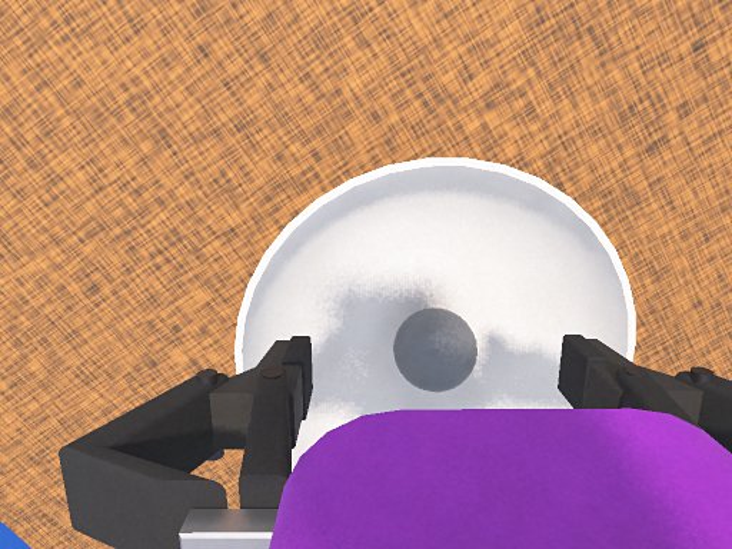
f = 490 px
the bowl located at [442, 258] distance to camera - 25.9 centimeters
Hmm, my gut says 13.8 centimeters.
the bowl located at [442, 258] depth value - 25.9 centimeters
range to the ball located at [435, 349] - 23 centimeters
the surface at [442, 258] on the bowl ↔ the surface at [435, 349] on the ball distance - 5.4 centimeters
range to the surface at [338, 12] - 22.6 centimeters
